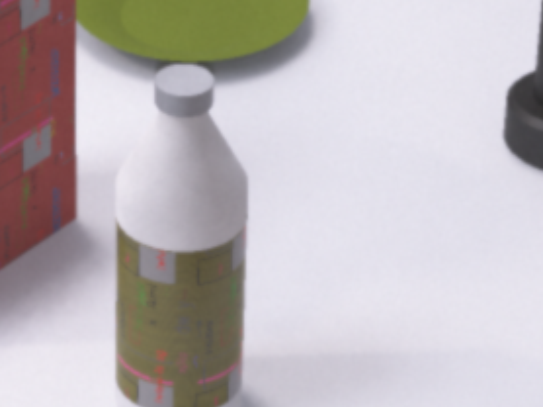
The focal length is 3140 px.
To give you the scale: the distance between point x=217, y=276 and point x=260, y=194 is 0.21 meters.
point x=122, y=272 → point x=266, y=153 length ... 0.24 meters
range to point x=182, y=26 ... 1.7 meters
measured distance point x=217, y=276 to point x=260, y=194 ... 0.21 meters
